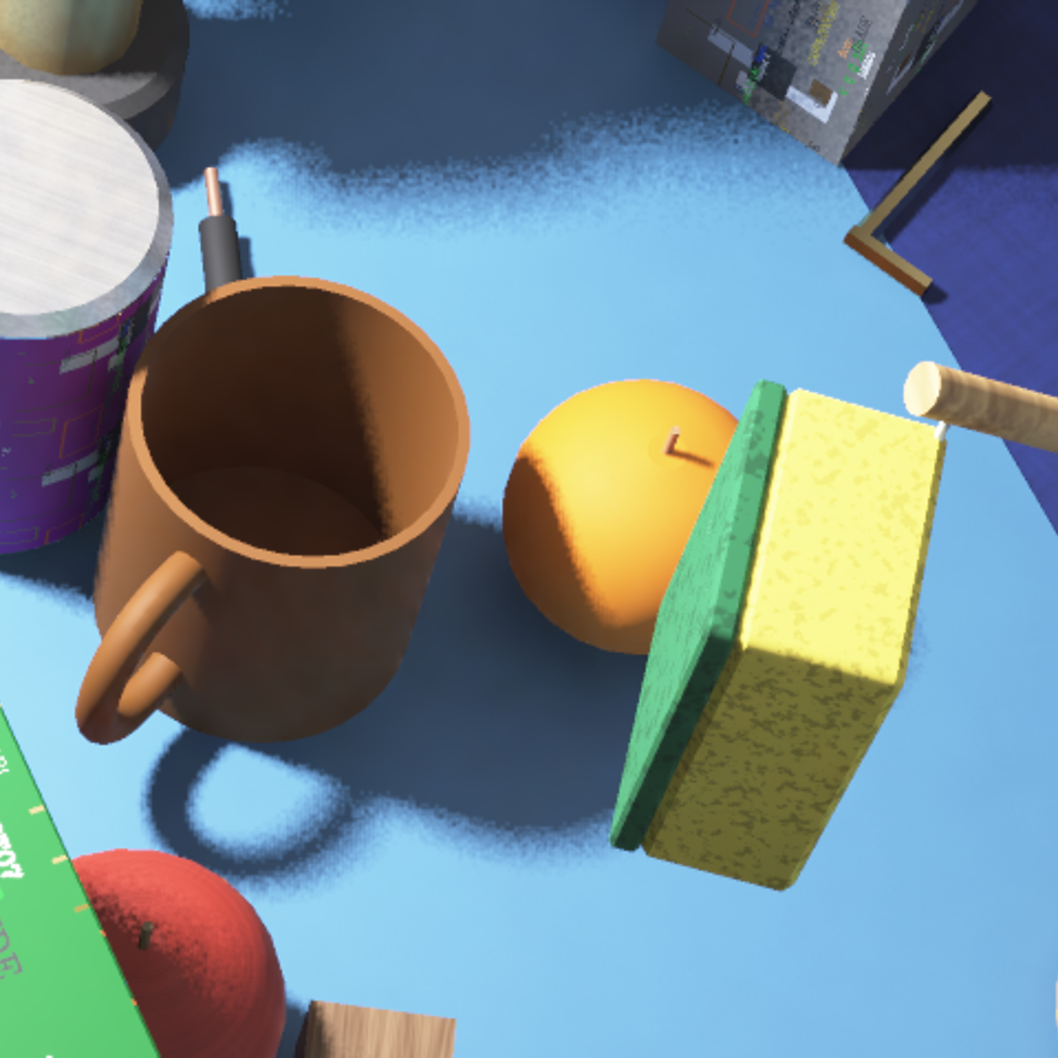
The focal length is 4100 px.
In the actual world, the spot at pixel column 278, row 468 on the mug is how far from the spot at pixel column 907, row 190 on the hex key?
About 20.7 cm.
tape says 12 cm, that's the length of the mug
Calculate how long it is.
12 cm.
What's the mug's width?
About 8 cm.
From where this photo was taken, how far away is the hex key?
About 117.4 cm.
